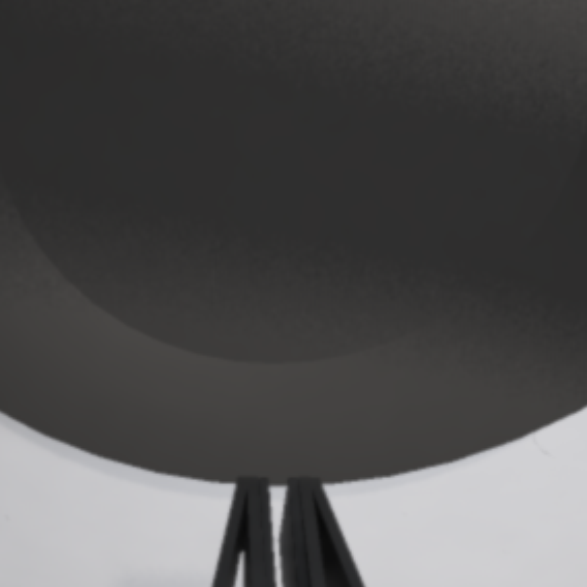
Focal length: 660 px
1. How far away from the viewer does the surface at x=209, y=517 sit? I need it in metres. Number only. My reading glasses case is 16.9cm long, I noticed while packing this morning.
0.301
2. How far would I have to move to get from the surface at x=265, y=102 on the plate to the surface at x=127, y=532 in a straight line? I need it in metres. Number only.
0.226
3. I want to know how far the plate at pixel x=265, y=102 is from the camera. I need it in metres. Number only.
0.173
